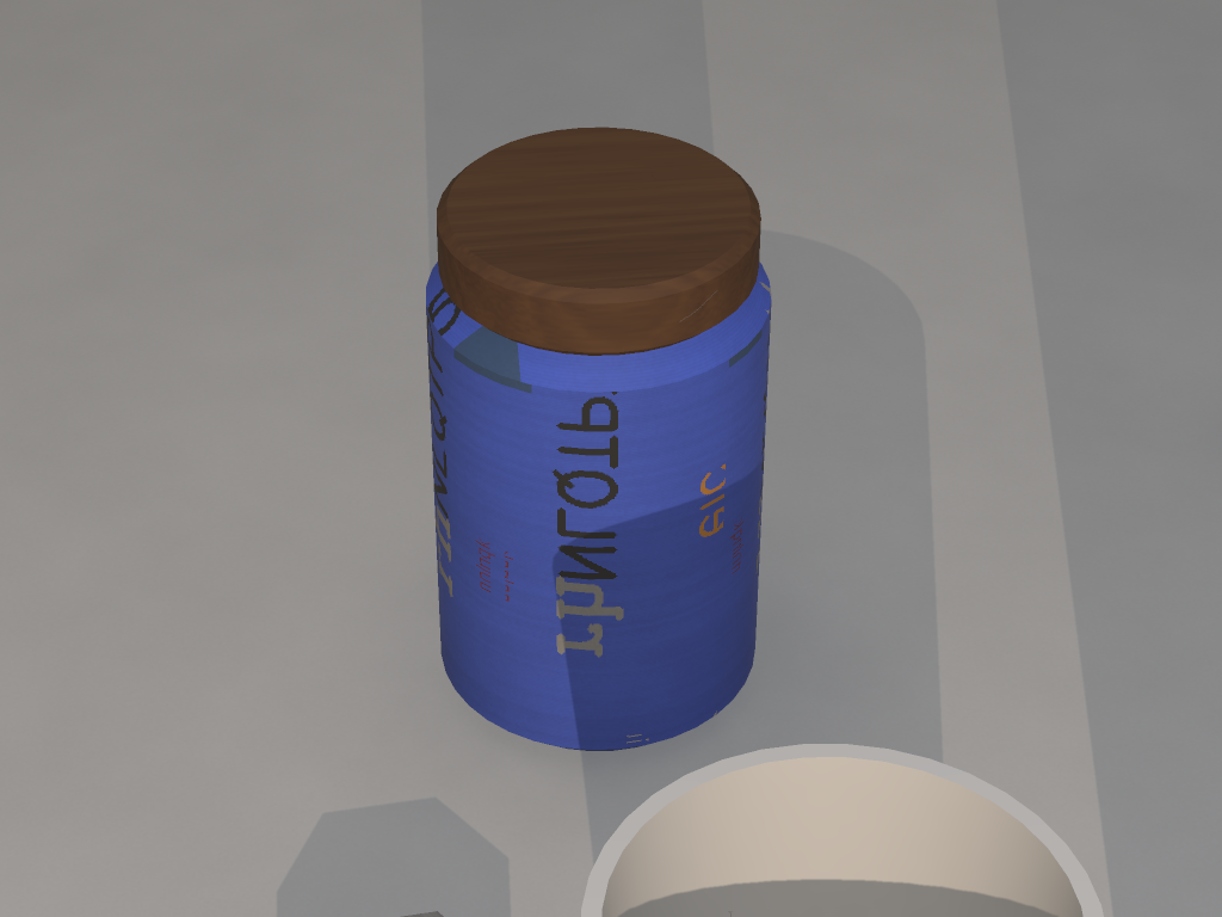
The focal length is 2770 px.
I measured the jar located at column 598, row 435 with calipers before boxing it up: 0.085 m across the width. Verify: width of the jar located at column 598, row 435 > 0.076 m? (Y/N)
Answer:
Y
